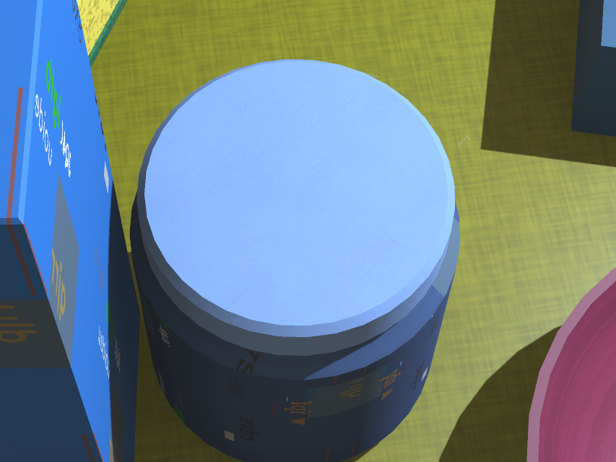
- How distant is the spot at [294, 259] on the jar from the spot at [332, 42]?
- 16cm
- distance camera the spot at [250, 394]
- 35.1cm
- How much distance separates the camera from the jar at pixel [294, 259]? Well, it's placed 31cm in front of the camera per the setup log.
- 31cm
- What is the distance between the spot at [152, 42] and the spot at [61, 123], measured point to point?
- 19.8cm
